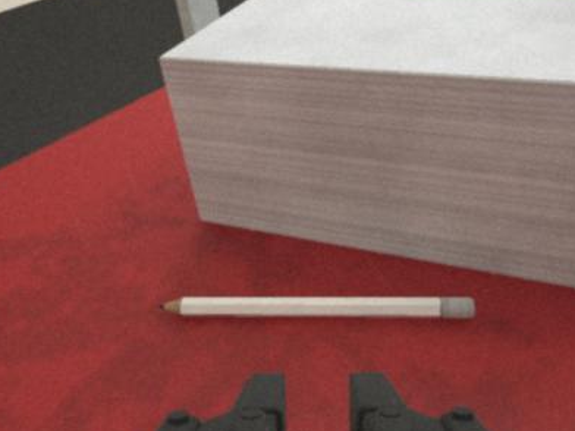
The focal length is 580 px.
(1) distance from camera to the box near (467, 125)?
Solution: 0.209 m
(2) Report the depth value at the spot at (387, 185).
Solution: 0.24 m
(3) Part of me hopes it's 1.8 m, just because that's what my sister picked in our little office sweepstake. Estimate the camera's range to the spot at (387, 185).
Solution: 0.24 m
